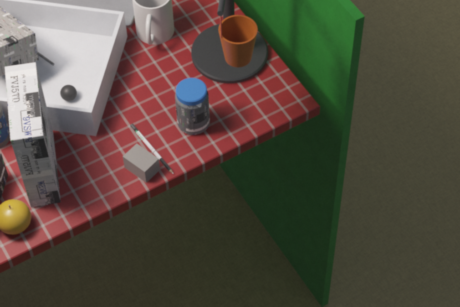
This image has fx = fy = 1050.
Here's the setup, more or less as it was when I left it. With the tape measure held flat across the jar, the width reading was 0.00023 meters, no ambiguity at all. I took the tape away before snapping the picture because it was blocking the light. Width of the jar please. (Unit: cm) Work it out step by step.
0.00023 meters can't be right, so I'll go by the picture.
Distance from the camera ≈ 198.9 cm
Opposite edges: (175, 107), (208, 105)
Span in pixels = sqrt((208 - 175)^2 + (107 - 105)^2) = 33 px
Real span = distance from the camera * span in pixels / focal length = 198.9 * 33 / 1050 = 6.3 cm
